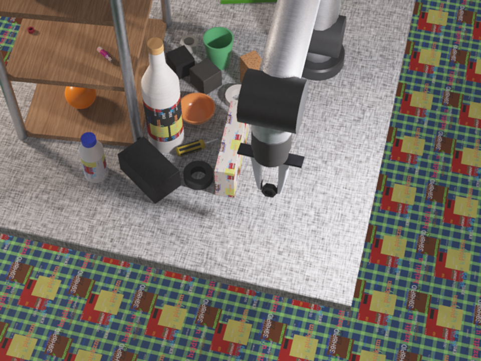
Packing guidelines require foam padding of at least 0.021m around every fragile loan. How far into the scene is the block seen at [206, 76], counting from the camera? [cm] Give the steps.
Actual span ~ 6.9 cm
Opposite edges: (193, 84), (218, 68)
Span in the image = sqrt((218 - 193)**2 + (84 - 68)**2) = 30 px
Focal length ~ 950 px
Depth = focal length * actual span / span in the image = 950 * 6.9 / 30 = 218.5 cm
